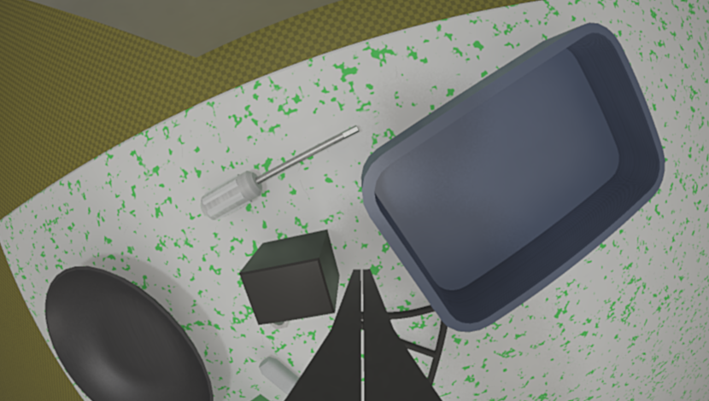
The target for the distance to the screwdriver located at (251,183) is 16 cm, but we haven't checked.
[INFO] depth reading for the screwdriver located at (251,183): 21.5 cm
